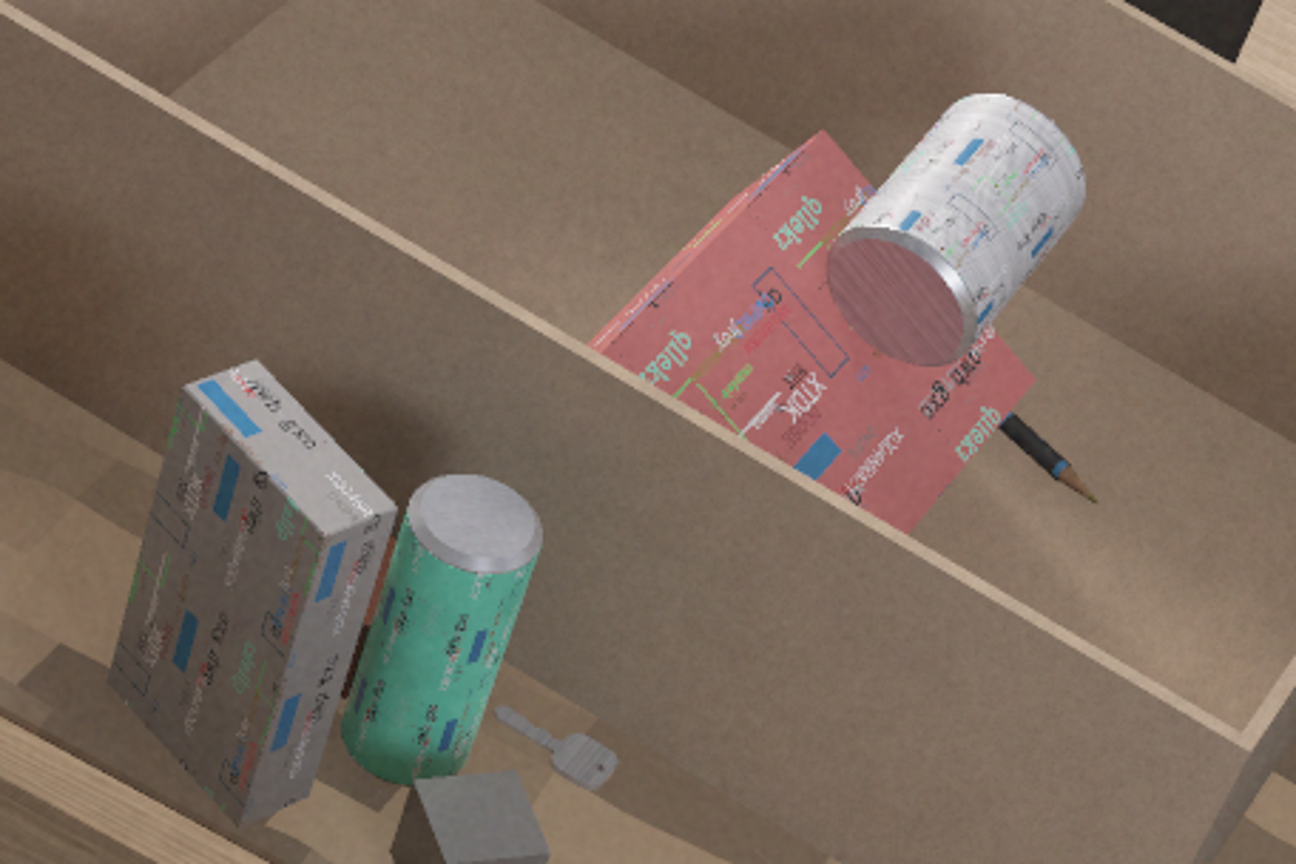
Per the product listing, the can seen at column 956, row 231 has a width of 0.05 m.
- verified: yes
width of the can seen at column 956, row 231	0.05 m
